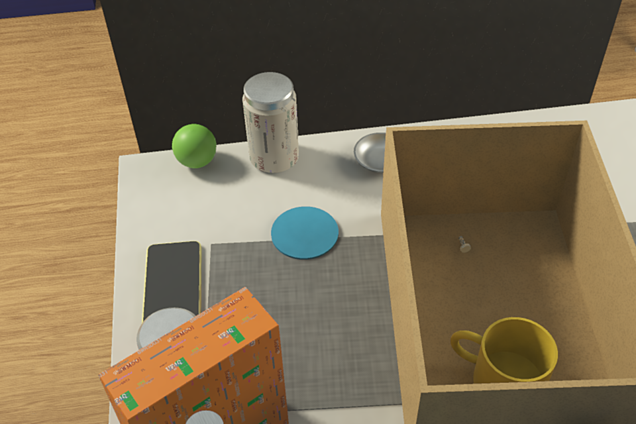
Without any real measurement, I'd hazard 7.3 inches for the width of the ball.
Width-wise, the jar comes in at 2.9 inches.
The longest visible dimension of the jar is 6 inches.
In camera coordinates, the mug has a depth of 38.2 inches.
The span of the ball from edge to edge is 2.5 inches.
